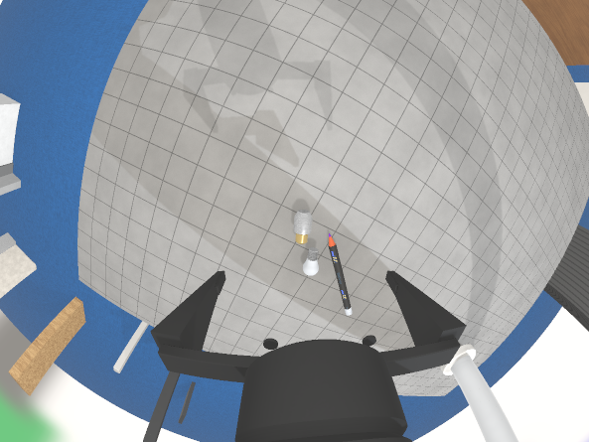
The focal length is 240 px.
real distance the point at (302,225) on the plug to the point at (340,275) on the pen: 86 millimeters
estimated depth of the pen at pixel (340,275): 284 millimeters
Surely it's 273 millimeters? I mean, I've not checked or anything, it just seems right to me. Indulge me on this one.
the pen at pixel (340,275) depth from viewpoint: 284 millimeters
